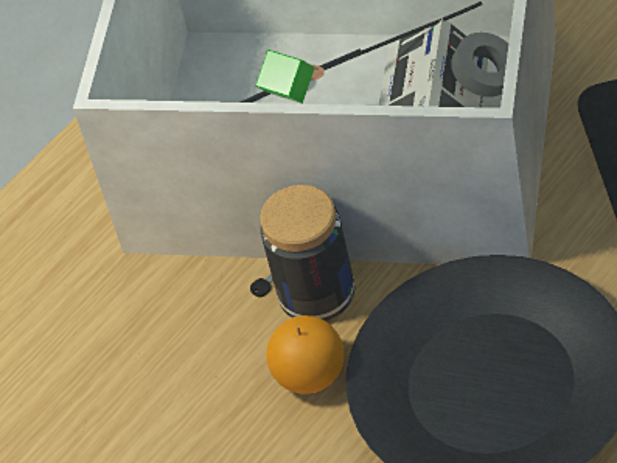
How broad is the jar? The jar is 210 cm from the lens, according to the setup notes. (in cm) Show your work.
Distance from the camera ≈ 210.0 cm (from the question)
Opposite edges: (269, 263), (346, 243)
Apparent span = √((346 - 269)² + (263 - 243)²) = 80 px
Focal length ≈ 2290 px
True span = distance from the camera · apparent span / focal length = 210.0 · 80 / 2290 = 7.3 cm
